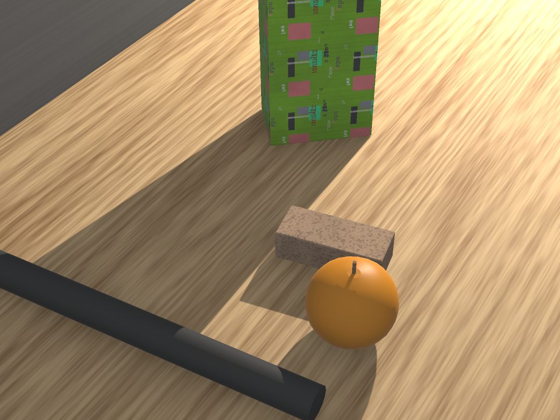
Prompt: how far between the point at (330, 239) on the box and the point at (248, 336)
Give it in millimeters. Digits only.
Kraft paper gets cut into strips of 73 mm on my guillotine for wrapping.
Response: 94

